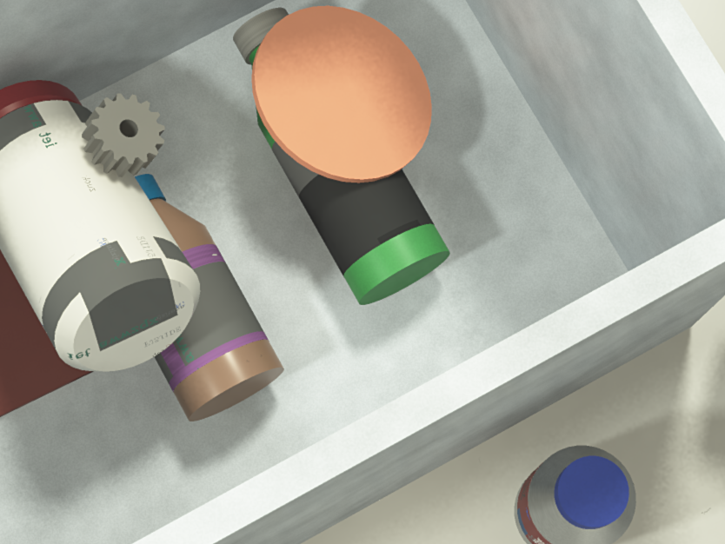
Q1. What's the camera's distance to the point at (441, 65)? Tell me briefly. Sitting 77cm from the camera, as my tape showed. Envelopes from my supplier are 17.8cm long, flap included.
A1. It's 77cm away.

